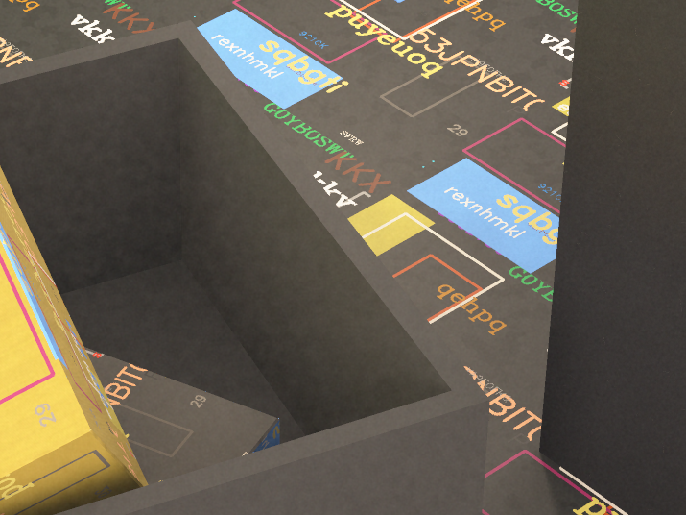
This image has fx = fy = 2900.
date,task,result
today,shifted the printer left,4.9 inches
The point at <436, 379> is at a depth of 40.8 inches.
